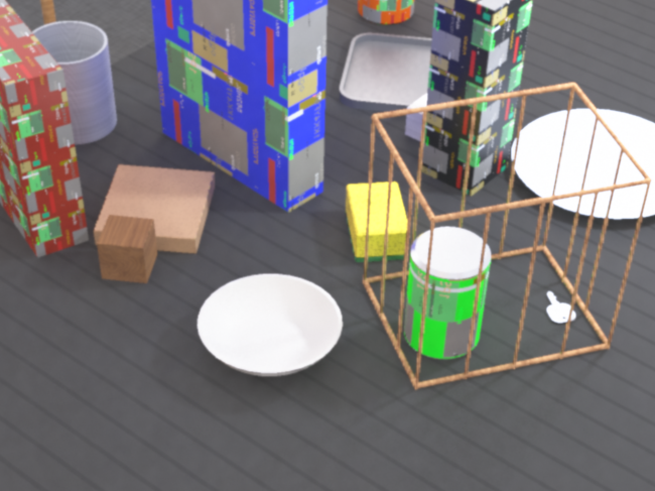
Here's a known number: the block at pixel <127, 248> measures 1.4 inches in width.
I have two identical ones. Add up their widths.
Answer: 2.8 inches
